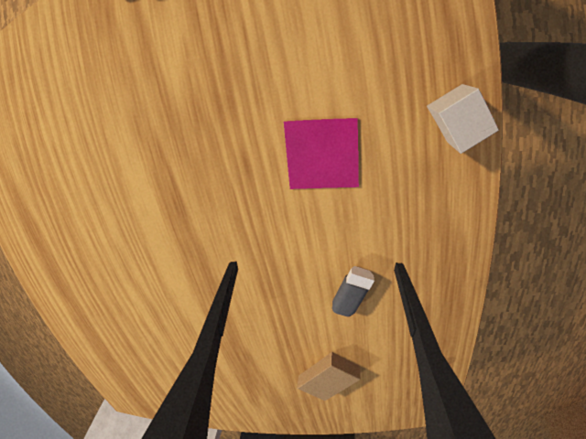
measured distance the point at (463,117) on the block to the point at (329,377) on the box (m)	0.322
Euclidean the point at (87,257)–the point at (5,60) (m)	0.268
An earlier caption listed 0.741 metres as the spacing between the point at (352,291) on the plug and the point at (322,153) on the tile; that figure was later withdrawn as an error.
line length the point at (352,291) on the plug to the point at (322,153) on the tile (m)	0.134
